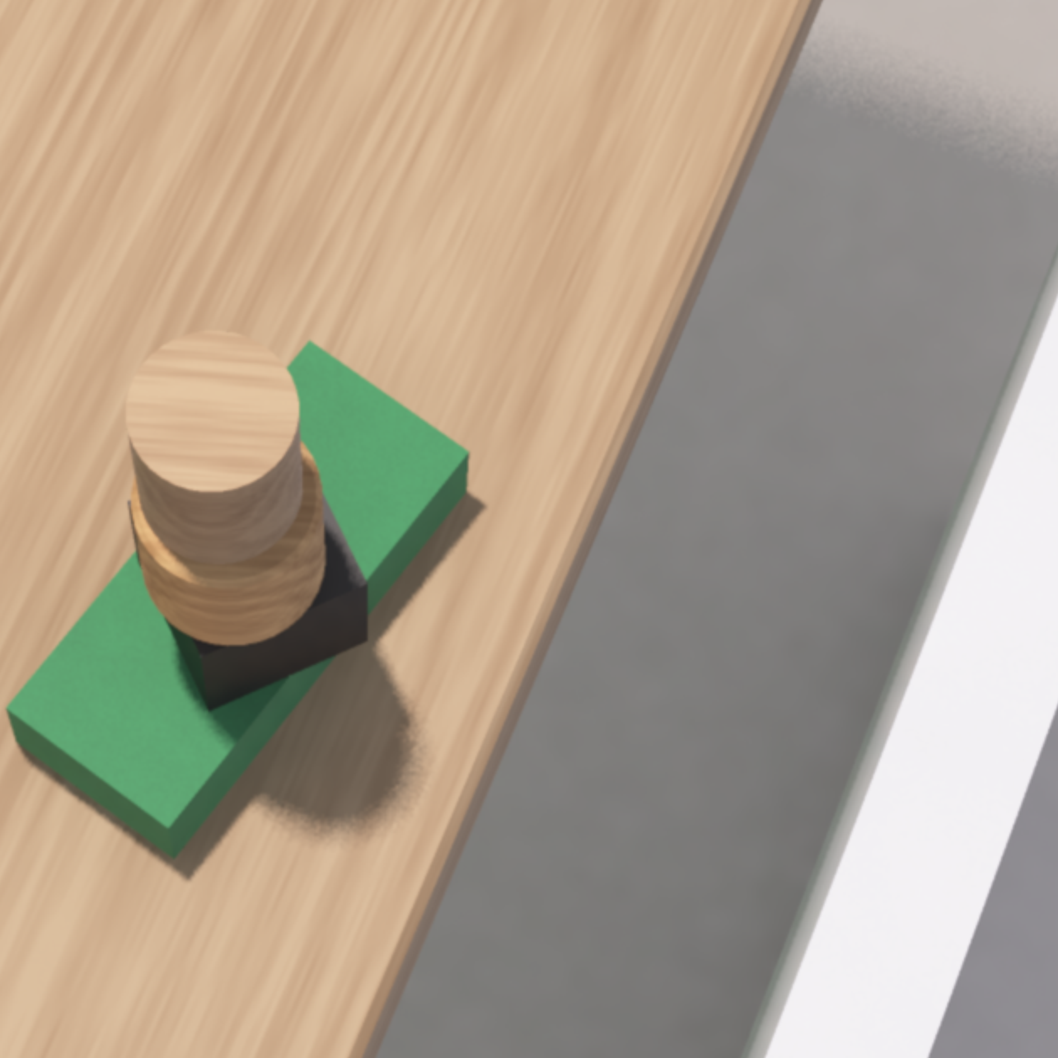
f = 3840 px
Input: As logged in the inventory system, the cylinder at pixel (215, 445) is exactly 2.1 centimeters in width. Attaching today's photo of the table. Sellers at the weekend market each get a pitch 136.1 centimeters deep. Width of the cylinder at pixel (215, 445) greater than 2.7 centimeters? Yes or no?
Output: no
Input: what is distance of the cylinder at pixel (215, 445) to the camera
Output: 48.1 centimeters
